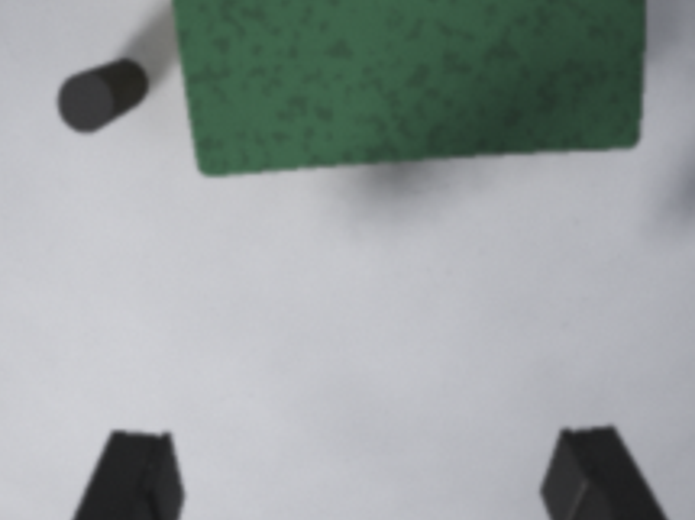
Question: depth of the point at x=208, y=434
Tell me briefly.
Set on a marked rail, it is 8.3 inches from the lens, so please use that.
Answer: Using the given value, 8.3 inches.

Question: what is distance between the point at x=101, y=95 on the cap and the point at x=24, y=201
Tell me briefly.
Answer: It comes to 2.7 inches.

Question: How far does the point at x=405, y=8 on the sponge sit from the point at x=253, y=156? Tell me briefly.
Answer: It comes to 1.9 inches.

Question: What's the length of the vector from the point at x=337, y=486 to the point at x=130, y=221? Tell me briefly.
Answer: Straight line: 5.5 inches.

